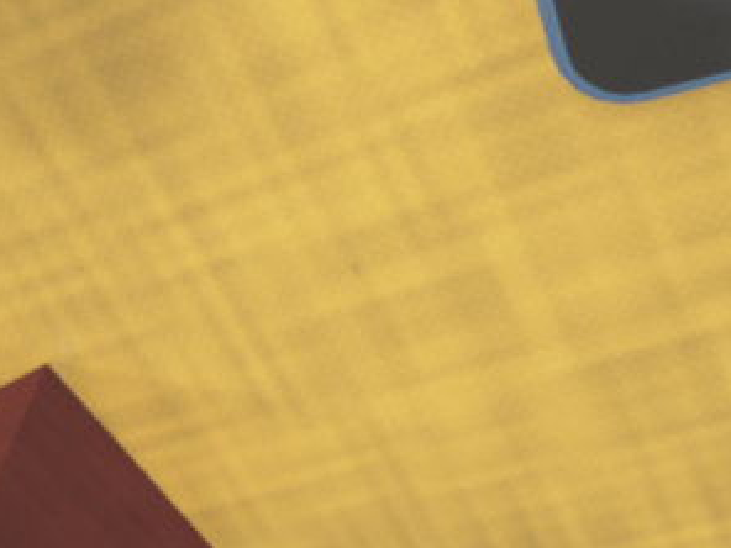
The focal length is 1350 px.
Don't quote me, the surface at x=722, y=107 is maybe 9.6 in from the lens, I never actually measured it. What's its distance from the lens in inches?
7 in
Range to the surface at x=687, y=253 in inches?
7.5 in
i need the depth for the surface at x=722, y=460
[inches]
8.3 in
